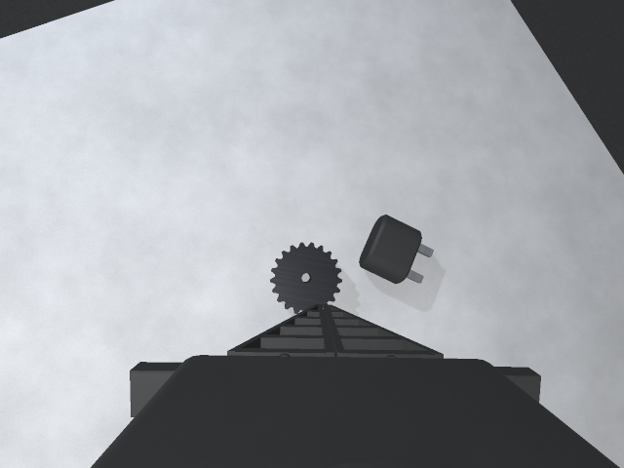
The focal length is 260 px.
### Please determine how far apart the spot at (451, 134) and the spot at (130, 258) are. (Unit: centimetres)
Approximately 28.3 centimetres.

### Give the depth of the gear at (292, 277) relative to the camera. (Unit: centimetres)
Approximately 18.5 centimetres.

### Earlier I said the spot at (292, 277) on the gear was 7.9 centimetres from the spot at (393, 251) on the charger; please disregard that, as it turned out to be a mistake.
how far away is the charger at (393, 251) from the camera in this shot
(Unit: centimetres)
Approximately 18.6 centimetres.

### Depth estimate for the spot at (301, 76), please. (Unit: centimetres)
Approximately 22.5 centimetres.

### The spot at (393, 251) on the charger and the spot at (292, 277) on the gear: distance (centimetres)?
Approximately 7.4 centimetres.

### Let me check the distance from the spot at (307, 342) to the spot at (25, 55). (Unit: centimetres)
Approximately 30.6 centimetres.

